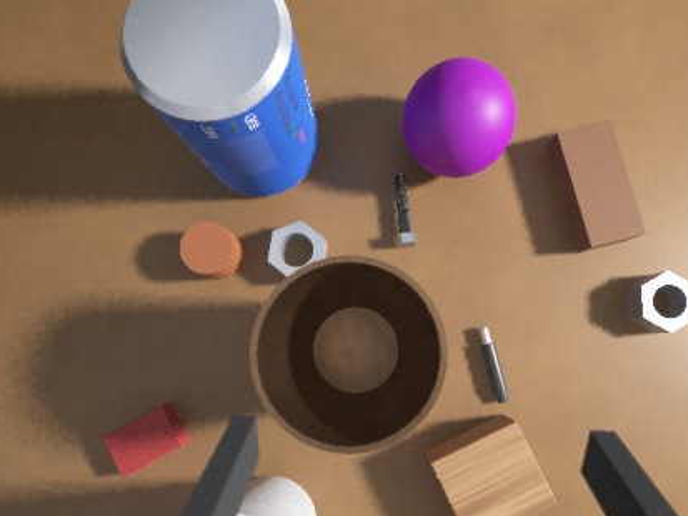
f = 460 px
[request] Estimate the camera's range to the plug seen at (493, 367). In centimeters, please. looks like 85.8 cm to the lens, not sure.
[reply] The camera is 27.2 cm from the plug seen at (493, 367).
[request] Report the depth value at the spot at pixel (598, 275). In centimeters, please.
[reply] About 28.6 cm from the camera.
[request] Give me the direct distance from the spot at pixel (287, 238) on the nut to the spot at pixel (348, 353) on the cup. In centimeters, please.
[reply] Estimated: 8.1 cm.
